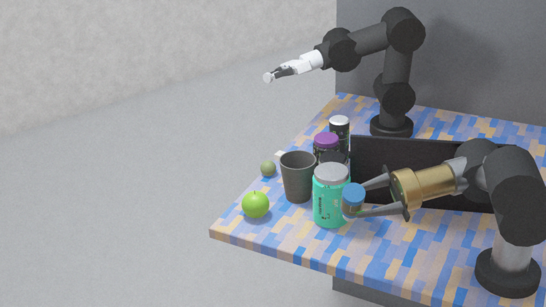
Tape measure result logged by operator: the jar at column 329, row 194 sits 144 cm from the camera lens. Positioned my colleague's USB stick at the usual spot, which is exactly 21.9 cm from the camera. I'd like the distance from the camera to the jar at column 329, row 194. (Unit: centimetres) 144 cm
